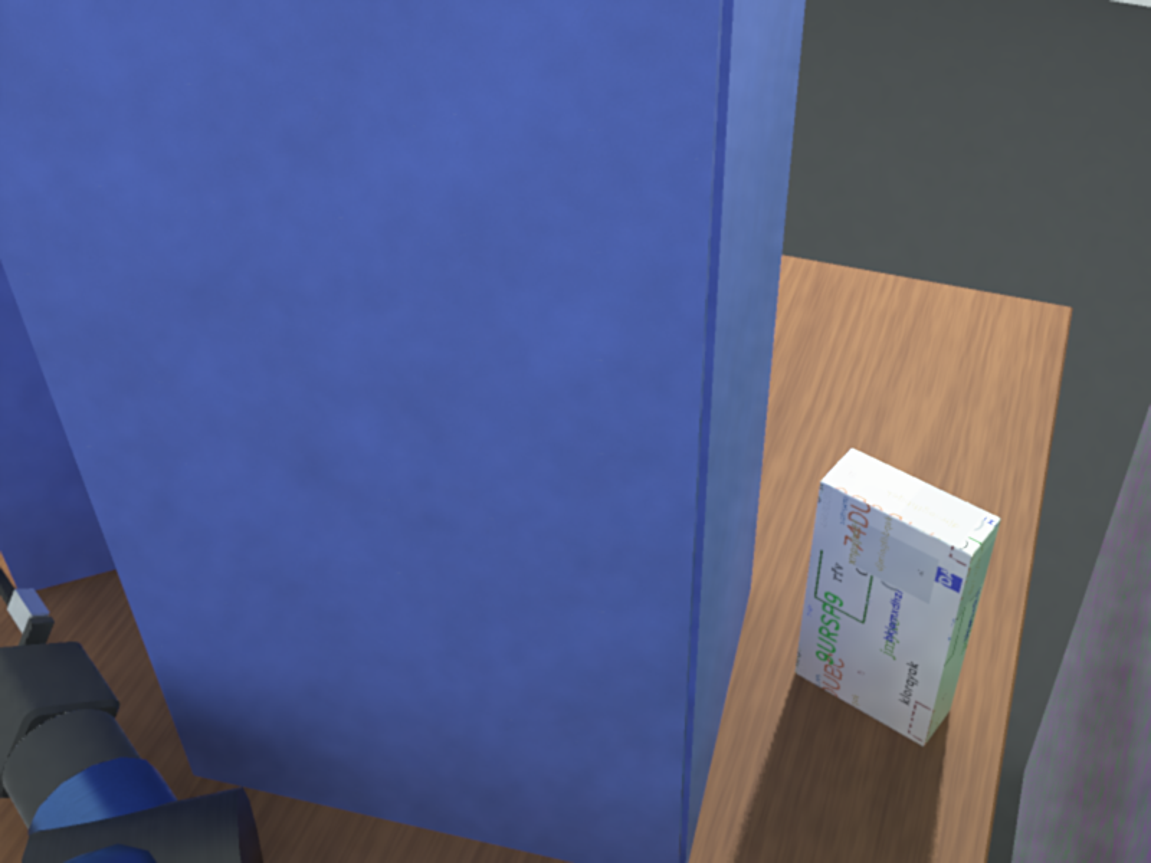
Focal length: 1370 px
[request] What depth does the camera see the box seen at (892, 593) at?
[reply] It's 32 inches away.
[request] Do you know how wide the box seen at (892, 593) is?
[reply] 4 inches wide.
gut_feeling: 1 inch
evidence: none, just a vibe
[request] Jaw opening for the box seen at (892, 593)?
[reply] 4 inches wide.
